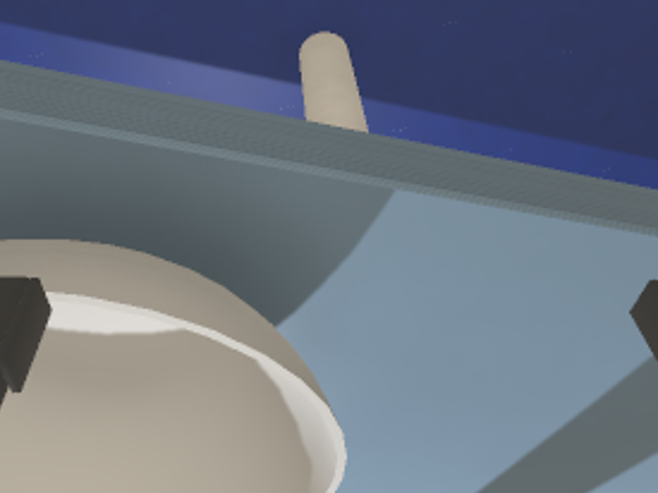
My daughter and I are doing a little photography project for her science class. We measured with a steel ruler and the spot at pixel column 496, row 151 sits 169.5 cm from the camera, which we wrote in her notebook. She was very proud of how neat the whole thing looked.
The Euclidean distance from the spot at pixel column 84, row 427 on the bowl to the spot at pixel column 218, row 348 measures 11.2 cm.
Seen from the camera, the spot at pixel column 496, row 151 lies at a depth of 169.5 cm.
